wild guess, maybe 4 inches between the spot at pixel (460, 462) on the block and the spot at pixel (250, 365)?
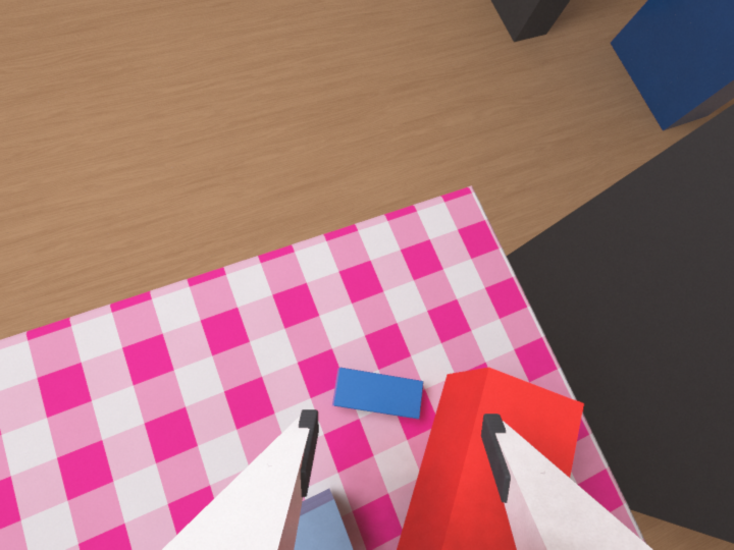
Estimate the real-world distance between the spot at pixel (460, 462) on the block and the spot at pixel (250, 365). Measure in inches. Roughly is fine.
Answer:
5 inches
